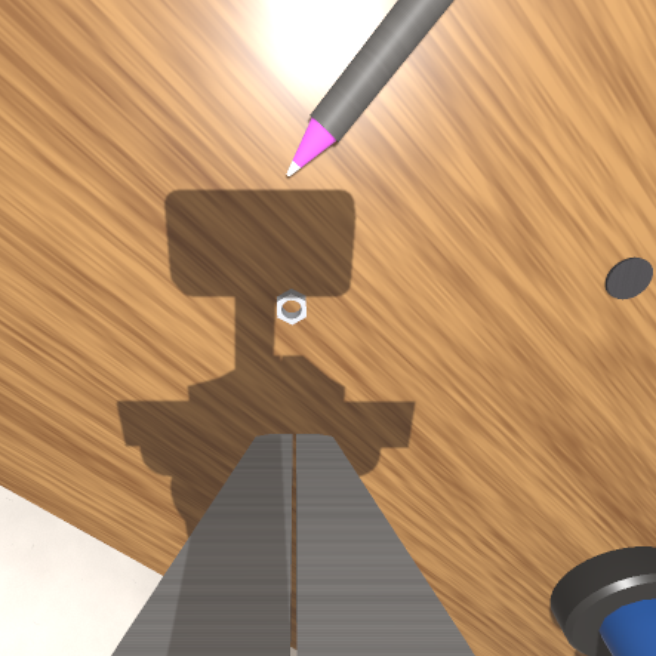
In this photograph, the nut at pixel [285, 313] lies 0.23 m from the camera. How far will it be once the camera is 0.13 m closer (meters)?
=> 0.1 m
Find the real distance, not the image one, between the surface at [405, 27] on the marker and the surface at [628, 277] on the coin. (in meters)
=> 0.175 m
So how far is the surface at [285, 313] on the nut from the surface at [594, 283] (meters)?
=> 0.171 m
